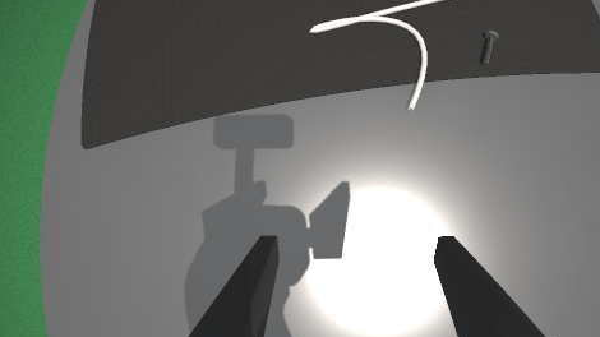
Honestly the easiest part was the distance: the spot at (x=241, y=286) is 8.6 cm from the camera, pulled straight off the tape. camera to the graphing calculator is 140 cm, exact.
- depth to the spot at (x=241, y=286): 8.6 cm
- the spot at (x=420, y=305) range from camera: 25.4 cm
